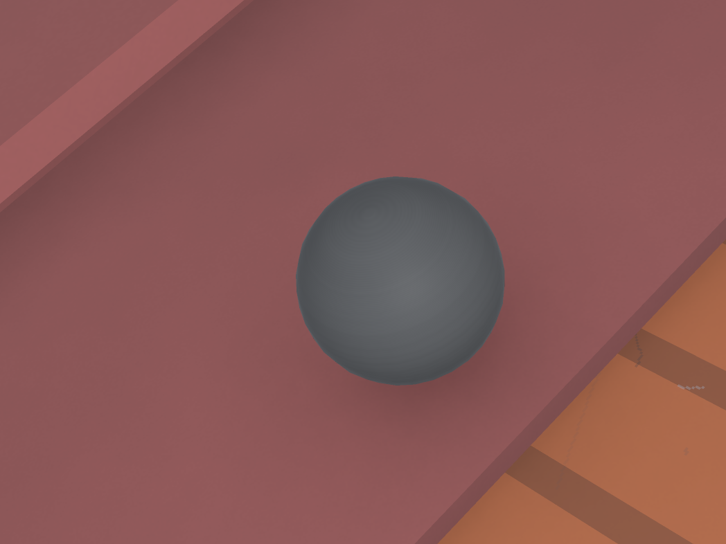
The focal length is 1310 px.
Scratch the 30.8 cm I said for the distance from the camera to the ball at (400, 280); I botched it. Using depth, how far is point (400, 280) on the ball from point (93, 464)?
Close to 9.3 cm.
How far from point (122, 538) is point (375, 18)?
Around 16.5 cm.
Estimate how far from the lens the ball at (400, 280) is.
25.5 cm, roughly.
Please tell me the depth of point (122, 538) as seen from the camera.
Maybe 28.5 cm.
